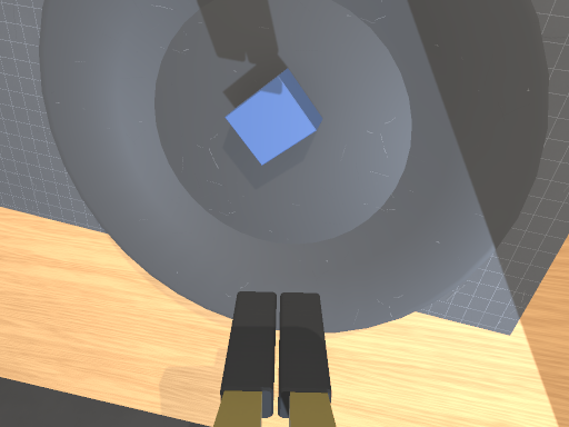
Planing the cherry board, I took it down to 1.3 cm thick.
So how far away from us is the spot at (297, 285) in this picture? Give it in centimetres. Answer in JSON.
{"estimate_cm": 24.4}
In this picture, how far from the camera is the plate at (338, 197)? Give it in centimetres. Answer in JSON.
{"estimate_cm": 21.8}
